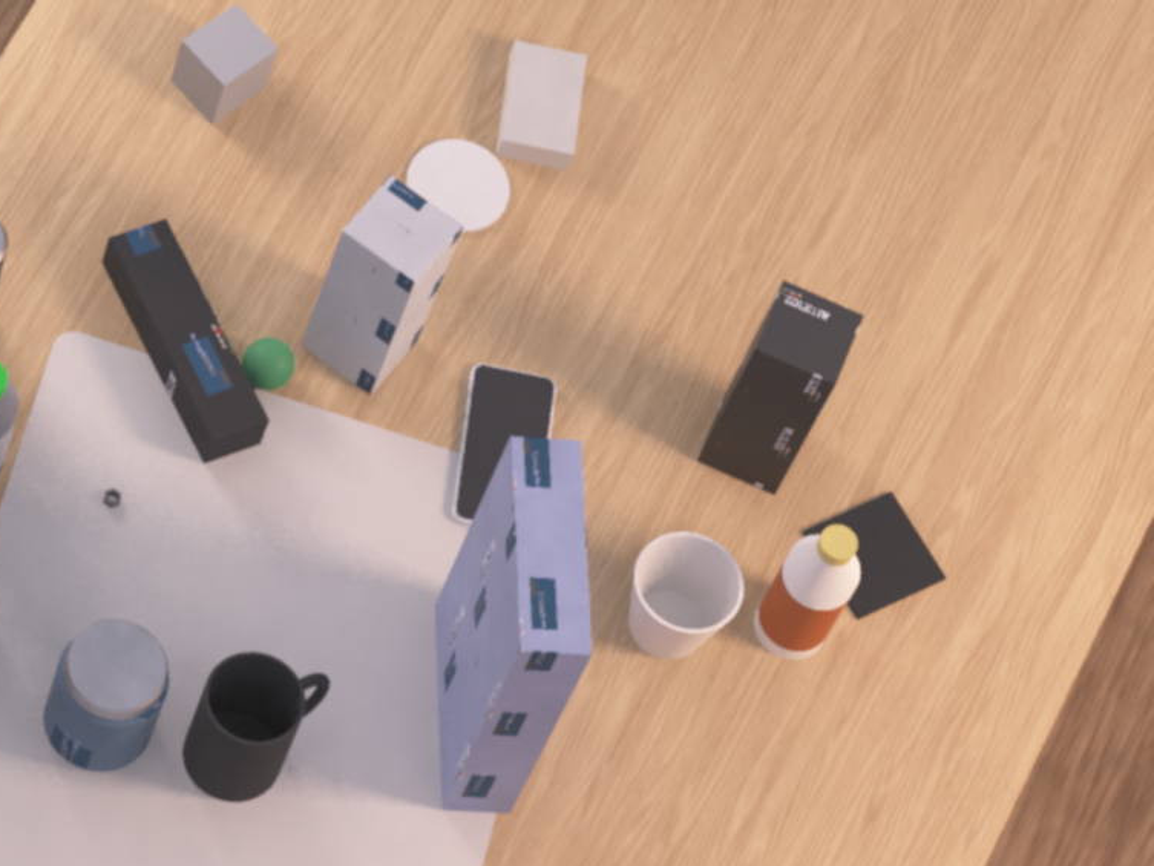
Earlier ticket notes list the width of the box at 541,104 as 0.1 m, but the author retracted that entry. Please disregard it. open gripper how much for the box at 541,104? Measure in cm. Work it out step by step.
Distance from the camera ≈ 457.0 cm
Edge pixels: (503, 99), (579, 110)
Apparent size = √((579 − 503)² + (110 − 99)²) = 77 px
Focal length ≈ 5510 px
True size = distance from the camera × apparent size ÷ focal length = 457.0 × 77 ÷ 5510 = 6.4 cm
